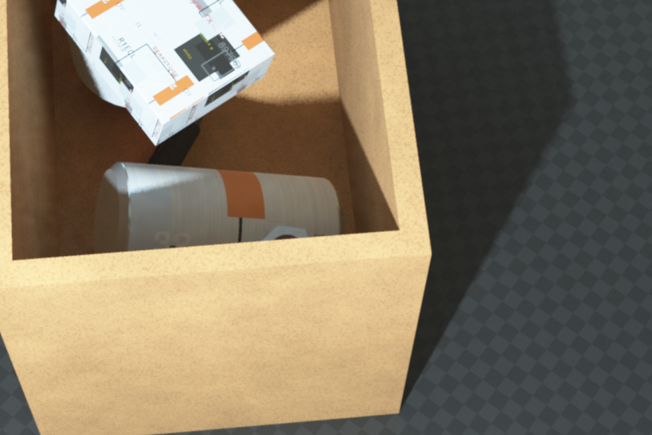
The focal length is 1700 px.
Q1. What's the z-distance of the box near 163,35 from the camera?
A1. 85.3 cm

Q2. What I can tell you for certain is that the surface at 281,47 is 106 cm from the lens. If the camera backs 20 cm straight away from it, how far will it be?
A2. 126 cm

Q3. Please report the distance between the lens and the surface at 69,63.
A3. 105.1 cm

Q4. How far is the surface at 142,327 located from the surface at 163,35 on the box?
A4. 15.1 cm

